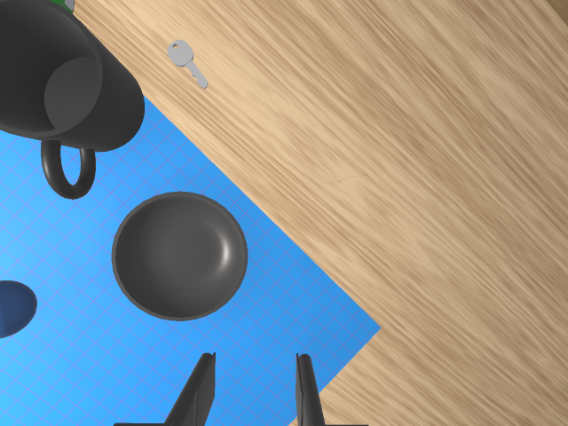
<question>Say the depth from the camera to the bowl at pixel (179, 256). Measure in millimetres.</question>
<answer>around 273 mm</answer>
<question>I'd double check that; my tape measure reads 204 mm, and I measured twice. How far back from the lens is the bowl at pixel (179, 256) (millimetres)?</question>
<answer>204 mm</answer>
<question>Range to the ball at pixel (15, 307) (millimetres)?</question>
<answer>around 173 mm</answer>
